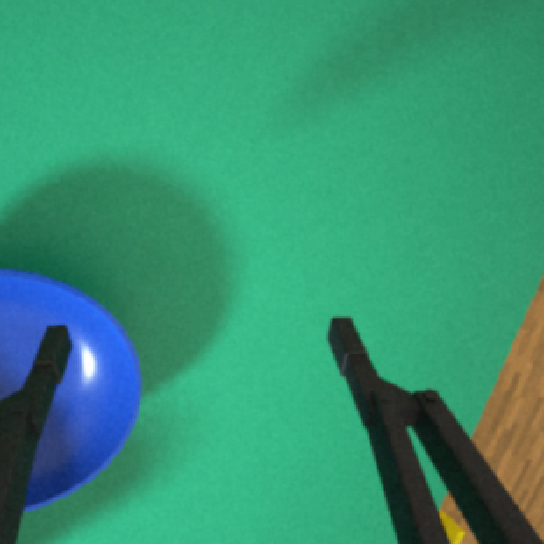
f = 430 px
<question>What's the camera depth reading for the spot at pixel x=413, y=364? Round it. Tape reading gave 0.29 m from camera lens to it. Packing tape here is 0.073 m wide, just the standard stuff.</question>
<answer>0.29 m.</answer>
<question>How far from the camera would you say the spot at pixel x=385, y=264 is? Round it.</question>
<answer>~0.25 m.</answer>
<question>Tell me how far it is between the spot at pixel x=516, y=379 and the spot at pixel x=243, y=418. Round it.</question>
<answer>~1.37 m.</answer>
